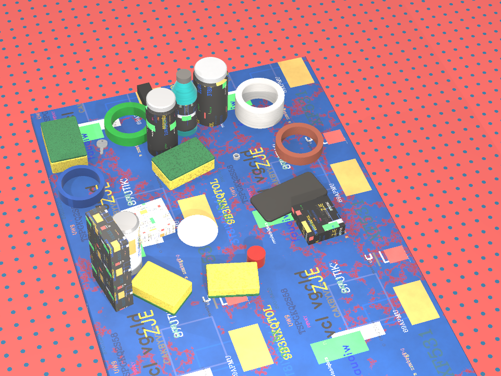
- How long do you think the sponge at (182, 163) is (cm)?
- 12 cm
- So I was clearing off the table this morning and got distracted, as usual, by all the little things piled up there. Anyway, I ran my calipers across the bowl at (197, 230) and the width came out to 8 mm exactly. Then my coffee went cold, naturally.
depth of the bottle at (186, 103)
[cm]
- 232 cm
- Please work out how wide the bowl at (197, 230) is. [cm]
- 8 mm can't be right. It looks like about 8 cm.
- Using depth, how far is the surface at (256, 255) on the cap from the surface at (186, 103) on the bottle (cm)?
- 37 cm
